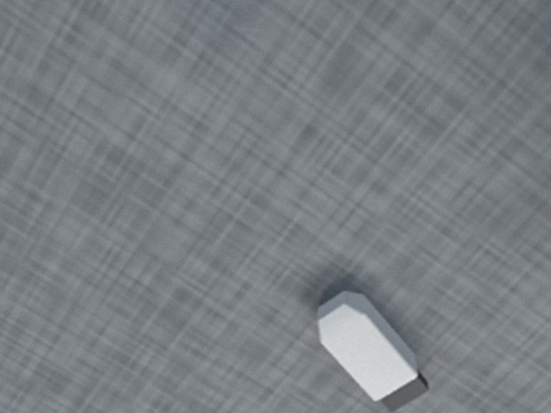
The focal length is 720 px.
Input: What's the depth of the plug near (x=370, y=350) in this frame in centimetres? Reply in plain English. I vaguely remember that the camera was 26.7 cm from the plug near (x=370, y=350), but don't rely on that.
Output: The plug near (x=370, y=350) has a depth from the camera of 24.2 centimeters.
